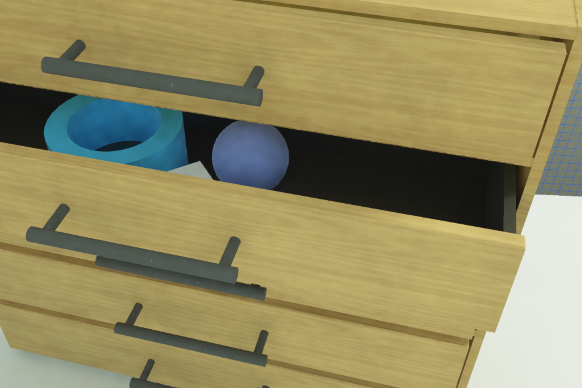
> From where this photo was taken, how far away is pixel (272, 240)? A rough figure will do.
approximately 18 in
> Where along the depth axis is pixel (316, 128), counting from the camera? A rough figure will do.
approximately 18 in
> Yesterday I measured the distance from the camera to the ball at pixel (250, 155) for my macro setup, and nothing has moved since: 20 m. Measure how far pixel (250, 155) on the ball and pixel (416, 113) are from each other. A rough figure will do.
approximately 5 in
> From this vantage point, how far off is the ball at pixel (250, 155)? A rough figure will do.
I think there's been a mix-up: it looks like 20 in, not 20 m.
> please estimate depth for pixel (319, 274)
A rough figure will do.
approximately 18 in
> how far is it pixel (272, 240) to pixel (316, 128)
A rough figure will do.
approximately 3 in
